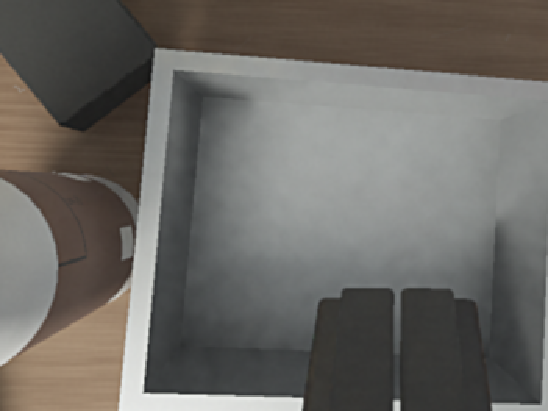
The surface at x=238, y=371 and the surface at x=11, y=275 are 8 cm apart.
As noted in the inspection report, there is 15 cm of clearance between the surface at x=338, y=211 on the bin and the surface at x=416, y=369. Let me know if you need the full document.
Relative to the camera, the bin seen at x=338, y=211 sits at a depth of 22 cm.
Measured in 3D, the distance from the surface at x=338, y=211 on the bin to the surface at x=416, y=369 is 15 cm.
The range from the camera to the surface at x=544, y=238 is 17 cm.
